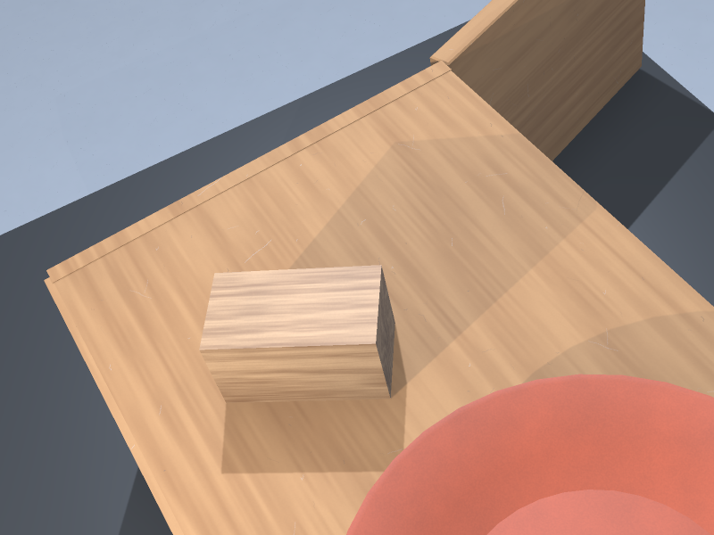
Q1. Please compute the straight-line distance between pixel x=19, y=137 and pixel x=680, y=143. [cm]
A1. My estimate is 174.6 cm.

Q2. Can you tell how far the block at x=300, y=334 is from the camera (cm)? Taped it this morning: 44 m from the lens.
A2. That 44 m doesn't fit this picture. I'd estimate 44 cm.

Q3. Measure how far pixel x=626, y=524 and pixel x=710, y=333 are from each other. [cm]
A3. I'd say 10.3 cm.

